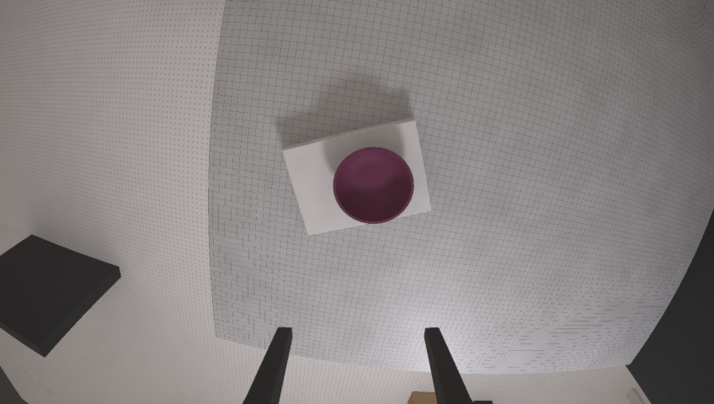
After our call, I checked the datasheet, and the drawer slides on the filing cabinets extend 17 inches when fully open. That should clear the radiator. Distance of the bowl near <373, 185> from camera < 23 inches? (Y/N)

Y

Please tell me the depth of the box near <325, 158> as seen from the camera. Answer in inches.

~14.5 inches

